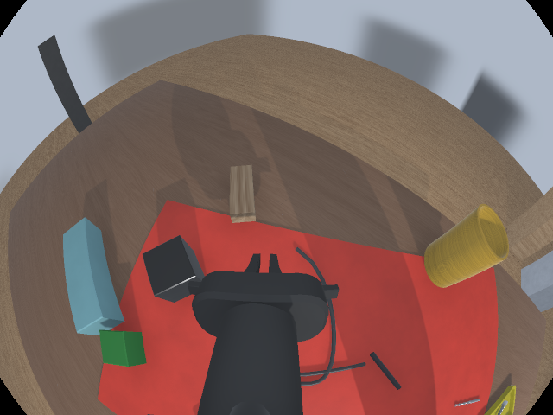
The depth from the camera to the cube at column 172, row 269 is 0.164m.
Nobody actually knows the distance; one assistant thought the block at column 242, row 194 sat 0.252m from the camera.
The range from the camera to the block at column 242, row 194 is 0.241m.
